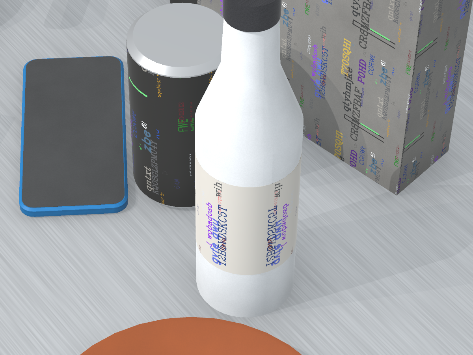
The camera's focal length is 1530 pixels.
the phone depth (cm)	101
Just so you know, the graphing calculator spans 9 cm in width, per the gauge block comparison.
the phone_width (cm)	7
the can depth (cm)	90
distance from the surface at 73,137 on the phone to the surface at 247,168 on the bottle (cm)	22
